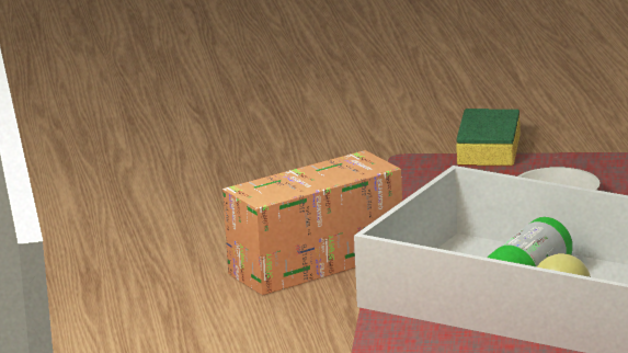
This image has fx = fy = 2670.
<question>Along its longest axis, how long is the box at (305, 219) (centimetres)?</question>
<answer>18 centimeters</answer>
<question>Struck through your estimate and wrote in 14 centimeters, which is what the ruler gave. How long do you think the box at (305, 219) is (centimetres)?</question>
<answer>14 centimeters</answer>
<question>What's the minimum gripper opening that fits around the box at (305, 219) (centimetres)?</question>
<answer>9 centimeters</answer>
